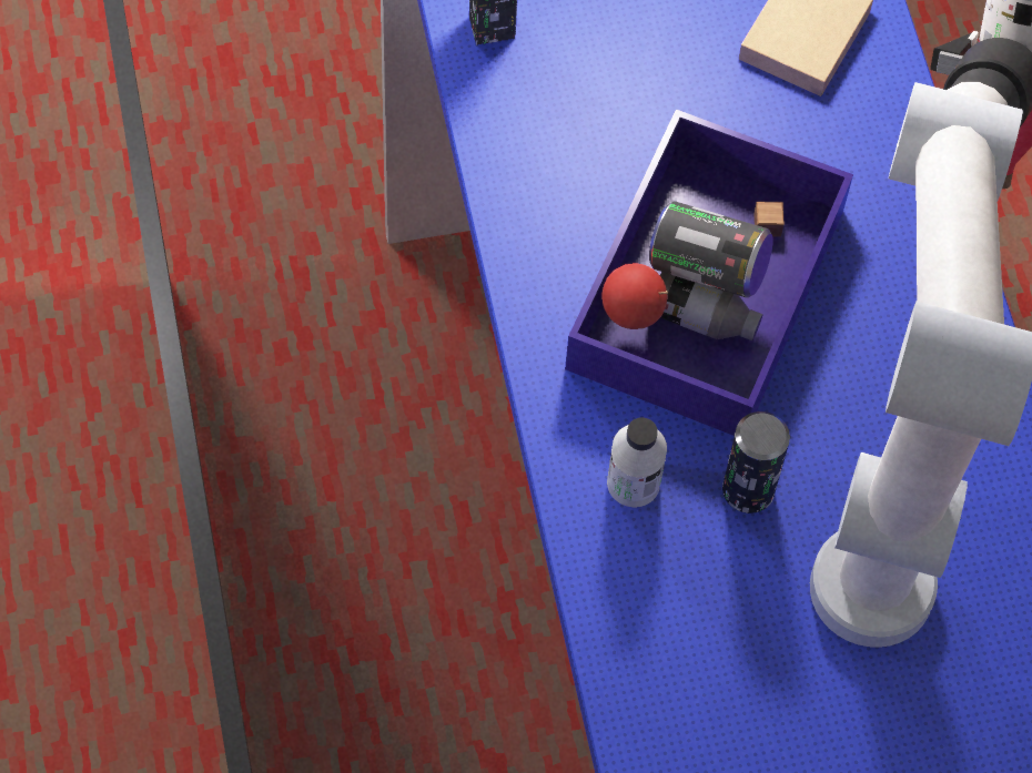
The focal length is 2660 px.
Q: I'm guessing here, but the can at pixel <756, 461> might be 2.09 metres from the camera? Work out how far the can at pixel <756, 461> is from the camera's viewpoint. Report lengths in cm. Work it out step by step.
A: Real size ~ 5.2 cm
Edges: (730, 456), (782, 468)
Size in the image = sqrt((782 - 730)**2 + (468 - 456)**2) = 53 px
Depth = focal length * real size / size in the image = 2660 * 5.2 / 53 = 261.0 cm
